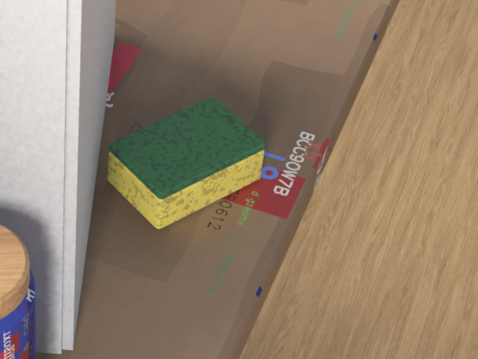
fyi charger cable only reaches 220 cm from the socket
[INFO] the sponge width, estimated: 6.4 cm
